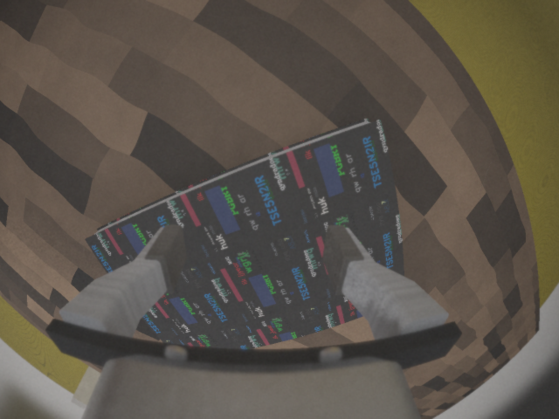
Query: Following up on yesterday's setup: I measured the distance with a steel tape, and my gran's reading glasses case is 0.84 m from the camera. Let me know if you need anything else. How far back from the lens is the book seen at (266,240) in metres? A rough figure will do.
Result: 0.14
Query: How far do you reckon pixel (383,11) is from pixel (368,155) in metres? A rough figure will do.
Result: 0.09
